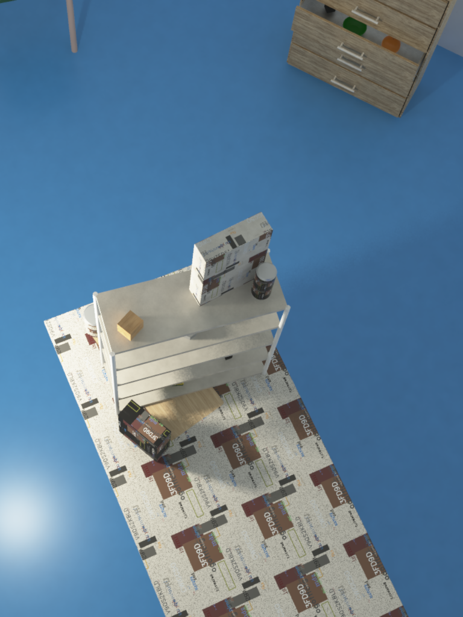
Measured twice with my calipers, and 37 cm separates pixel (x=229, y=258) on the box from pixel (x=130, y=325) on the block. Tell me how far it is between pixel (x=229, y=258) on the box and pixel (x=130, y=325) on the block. 37 cm
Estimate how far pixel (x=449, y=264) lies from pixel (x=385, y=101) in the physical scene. 93 cm
